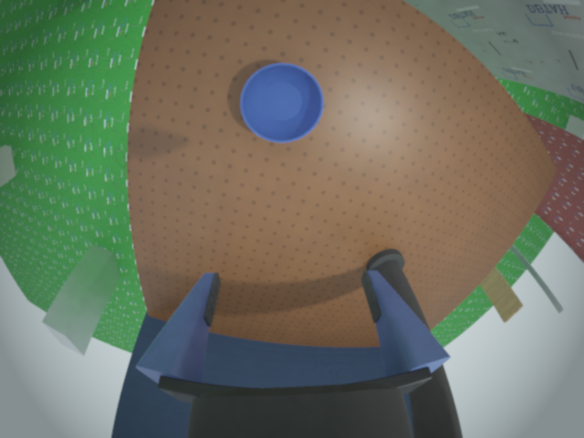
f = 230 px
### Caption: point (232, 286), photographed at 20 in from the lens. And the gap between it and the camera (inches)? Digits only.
20

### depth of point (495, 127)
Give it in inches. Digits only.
12.3

